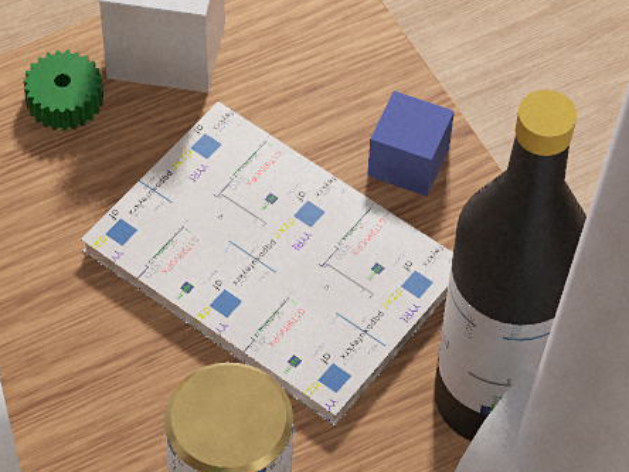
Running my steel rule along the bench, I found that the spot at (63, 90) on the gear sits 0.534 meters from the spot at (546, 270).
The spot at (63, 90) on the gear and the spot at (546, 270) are 0.534 meters apart.
